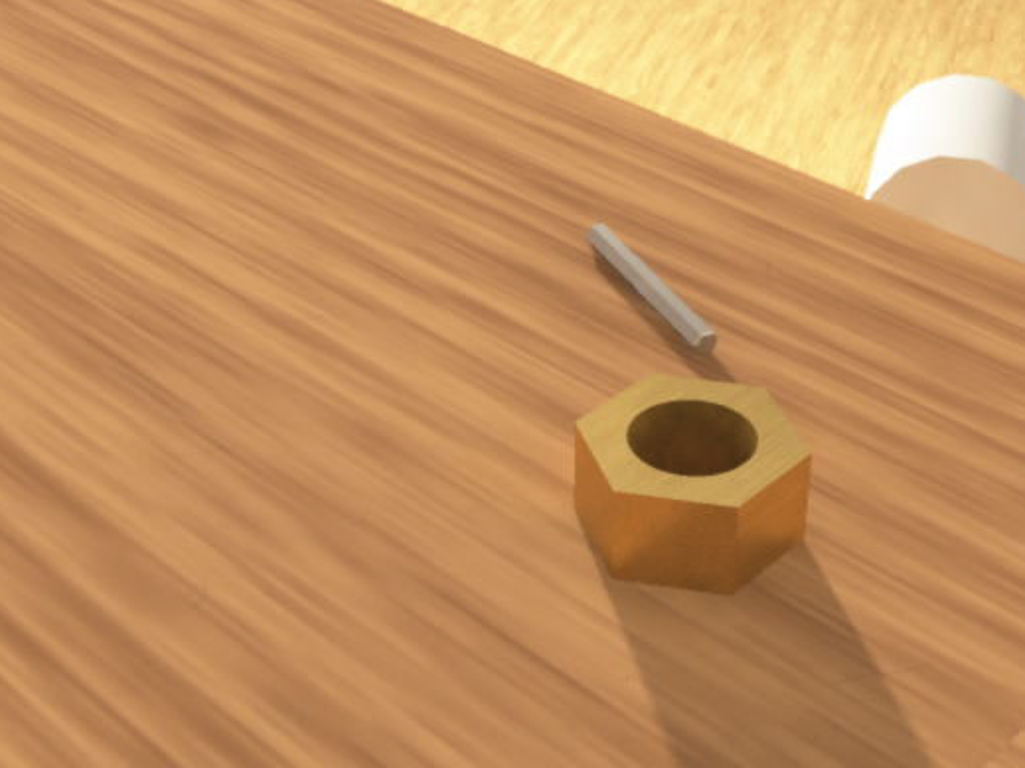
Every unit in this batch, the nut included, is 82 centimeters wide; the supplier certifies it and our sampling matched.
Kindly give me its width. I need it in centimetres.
It looks closer to 4 centimeters, so I'd double-check that 82 centimeters.
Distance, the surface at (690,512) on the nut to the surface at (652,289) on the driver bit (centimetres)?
I get 8 centimeters.
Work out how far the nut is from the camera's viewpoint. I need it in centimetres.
Approximately 27 centimeters.
